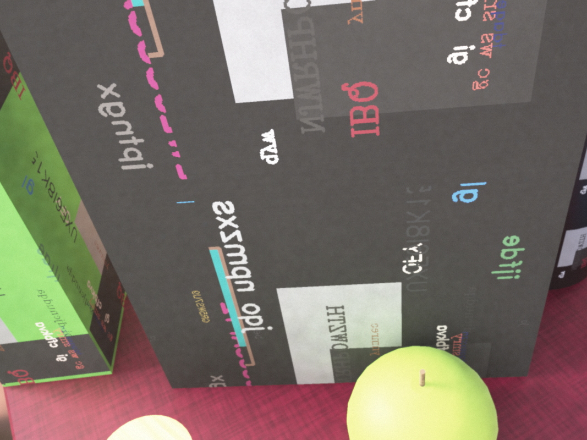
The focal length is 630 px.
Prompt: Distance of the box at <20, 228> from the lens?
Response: 28.5 centimeters

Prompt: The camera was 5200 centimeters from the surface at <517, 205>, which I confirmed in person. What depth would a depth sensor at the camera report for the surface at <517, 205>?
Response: That 5200 centimeters doesn't fit this picture. I'd estimate 24.9 centimeters.

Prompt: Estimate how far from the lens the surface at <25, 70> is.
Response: 21.6 centimeters

